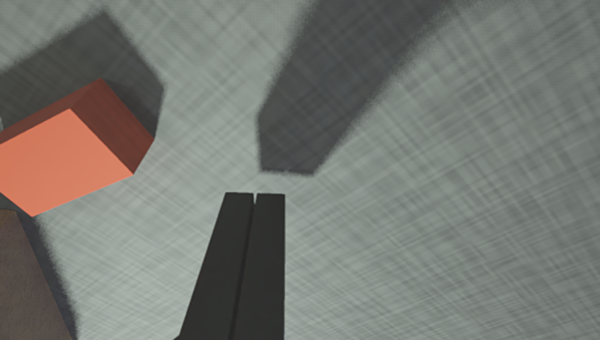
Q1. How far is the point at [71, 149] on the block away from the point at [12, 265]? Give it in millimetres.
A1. ~81 millimeters.

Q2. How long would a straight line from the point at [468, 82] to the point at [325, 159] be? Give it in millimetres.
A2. ~47 millimeters.

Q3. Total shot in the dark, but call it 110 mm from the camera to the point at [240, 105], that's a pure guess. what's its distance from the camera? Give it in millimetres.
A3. ~117 millimeters.

